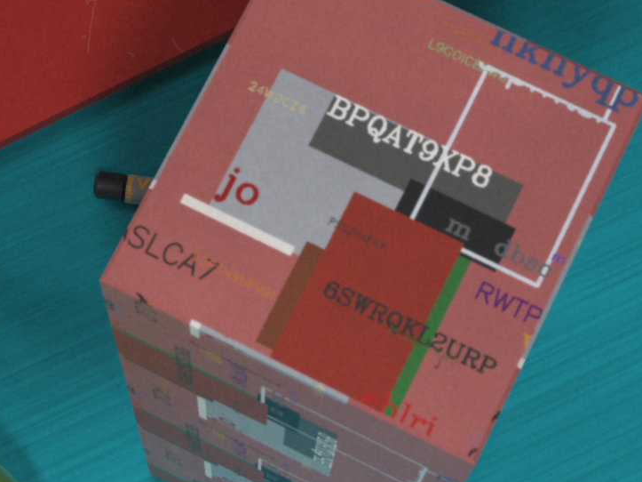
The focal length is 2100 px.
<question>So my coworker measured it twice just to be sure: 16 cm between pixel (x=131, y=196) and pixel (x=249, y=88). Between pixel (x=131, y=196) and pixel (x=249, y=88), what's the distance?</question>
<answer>16 cm.</answer>
